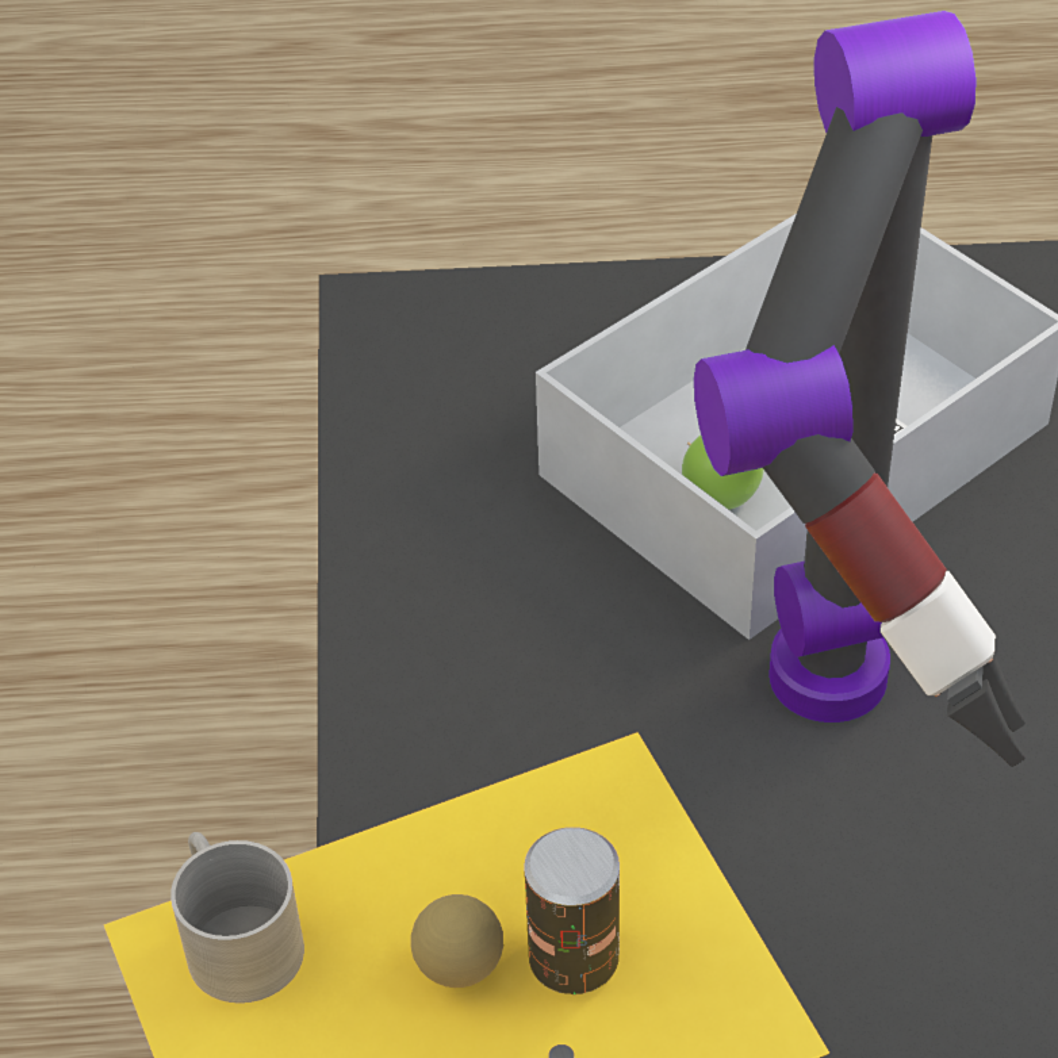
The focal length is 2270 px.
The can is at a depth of 1.55 metres.
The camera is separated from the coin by 1.61 metres.
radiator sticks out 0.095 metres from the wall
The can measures 0.06 metres across.
